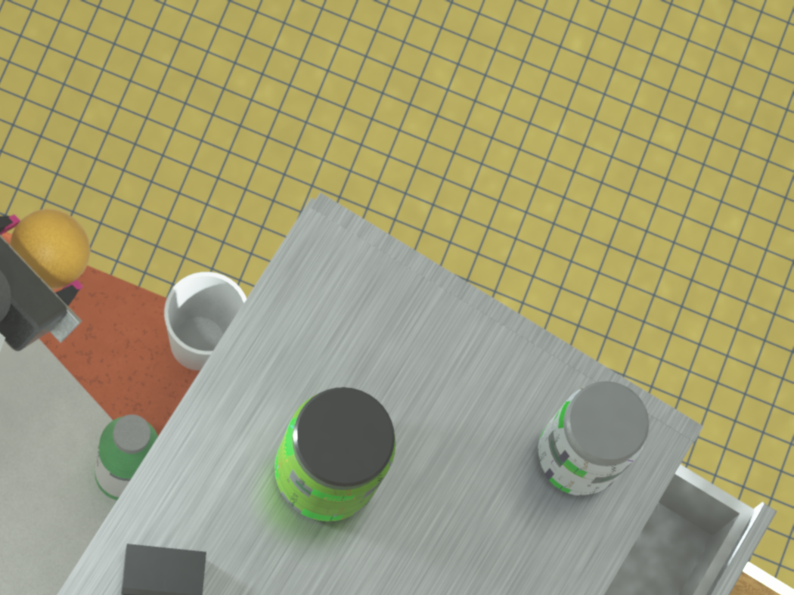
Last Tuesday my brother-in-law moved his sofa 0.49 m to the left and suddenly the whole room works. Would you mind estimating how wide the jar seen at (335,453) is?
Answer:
My estimate is 0.07 m.
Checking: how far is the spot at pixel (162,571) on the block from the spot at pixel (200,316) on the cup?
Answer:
~0.63 m
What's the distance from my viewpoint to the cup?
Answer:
The depth is 2.75 m.
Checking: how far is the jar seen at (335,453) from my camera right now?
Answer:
Its depth is about 2.08 m.
